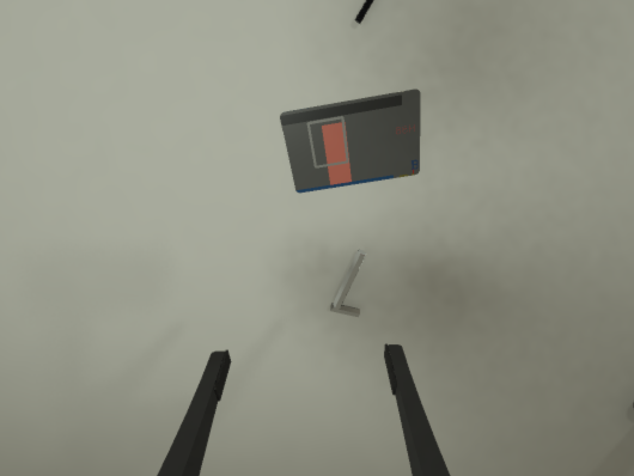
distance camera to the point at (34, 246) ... 9.6 in
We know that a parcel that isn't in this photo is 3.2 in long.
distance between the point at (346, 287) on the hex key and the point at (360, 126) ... 5 in
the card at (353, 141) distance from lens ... 8.1 in
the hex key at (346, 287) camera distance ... 10.3 in
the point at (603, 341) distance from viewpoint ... 12.3 in
